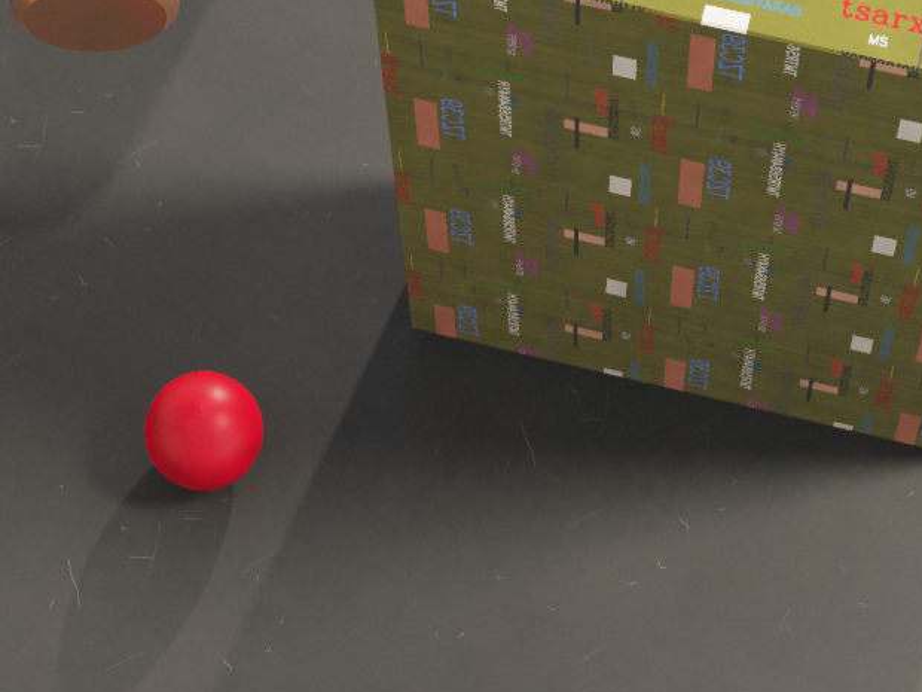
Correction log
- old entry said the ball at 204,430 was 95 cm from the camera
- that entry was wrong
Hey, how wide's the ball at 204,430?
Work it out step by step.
Distance: about 106.9 cm
Endpoints: (144, 431), (262, 431)
Span in pixels = 262 - 144 = 118 px
Focal length: about 3200 px
Actual span = distance * span in pixels / focal length = 106.9 * 118 / 3200 = 3.9 cm
